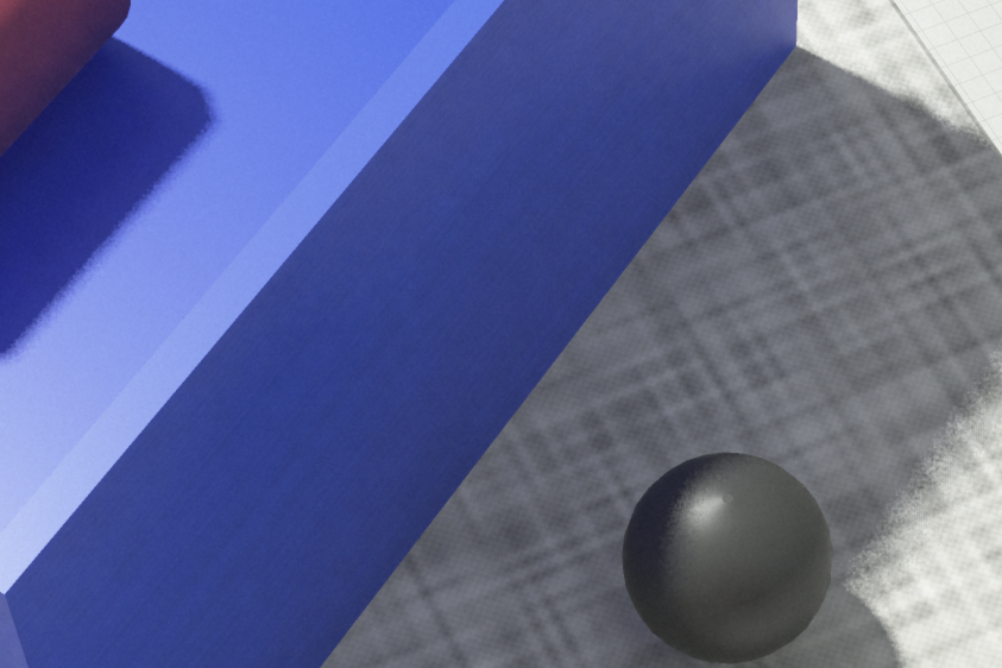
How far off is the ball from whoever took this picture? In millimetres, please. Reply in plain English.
It's about 637 mm away.
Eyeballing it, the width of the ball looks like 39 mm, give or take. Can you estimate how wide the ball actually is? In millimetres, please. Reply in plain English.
Roughly 40 mm.
